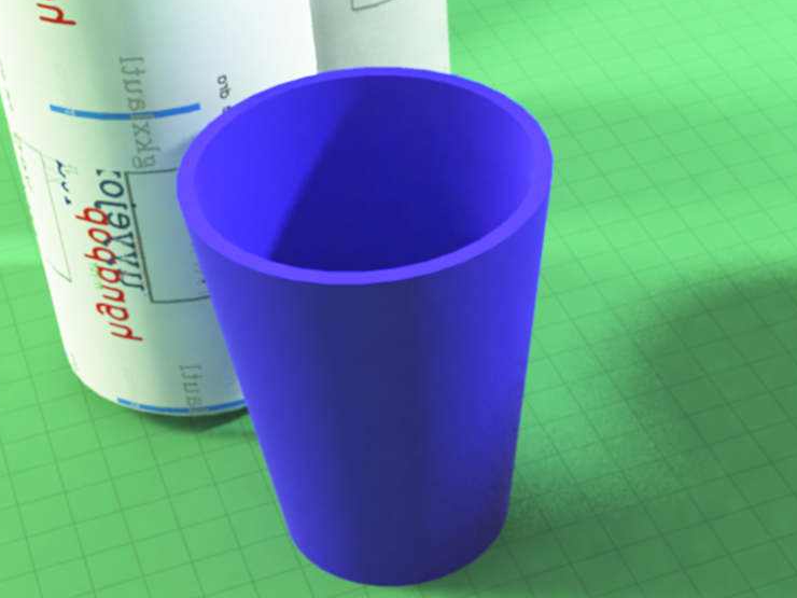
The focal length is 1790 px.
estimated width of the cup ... 57 millimetres
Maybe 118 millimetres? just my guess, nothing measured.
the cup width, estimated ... 57 millimetres
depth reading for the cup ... 300 millimetres
